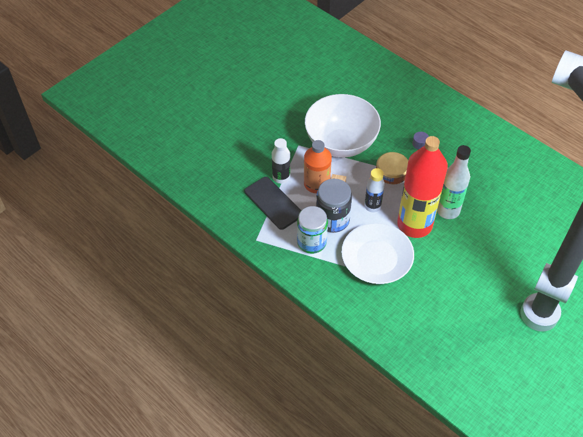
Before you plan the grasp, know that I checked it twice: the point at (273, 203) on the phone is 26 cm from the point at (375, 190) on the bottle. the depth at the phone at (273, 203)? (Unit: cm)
202 centimeters
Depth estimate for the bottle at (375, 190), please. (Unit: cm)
194 centimeters
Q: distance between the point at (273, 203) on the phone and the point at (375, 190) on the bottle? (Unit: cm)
26 centimeters
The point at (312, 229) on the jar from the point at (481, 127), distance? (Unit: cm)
62 centimeters
